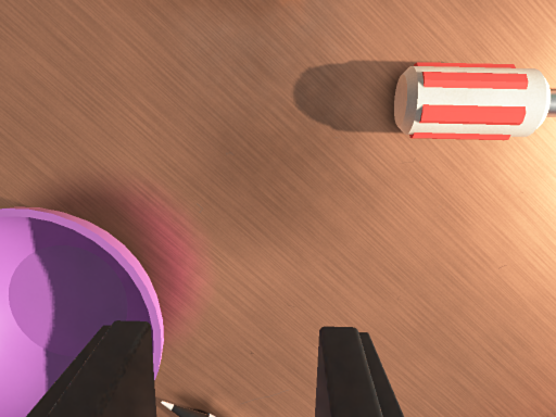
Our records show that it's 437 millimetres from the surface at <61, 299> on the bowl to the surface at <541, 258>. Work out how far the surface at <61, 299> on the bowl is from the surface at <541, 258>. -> 437 millimetres
